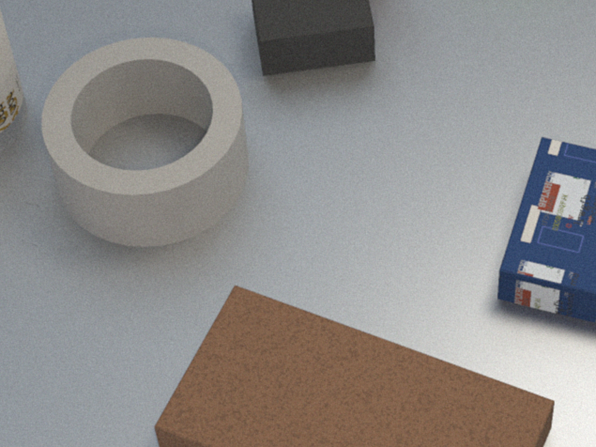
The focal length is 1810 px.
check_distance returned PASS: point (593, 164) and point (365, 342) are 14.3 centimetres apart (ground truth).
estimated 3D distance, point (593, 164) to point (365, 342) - 14.3 centimetres
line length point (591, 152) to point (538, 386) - 11.8 centimetres
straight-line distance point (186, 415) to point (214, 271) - 9.3 centimetres
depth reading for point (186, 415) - 77.8 centimetres
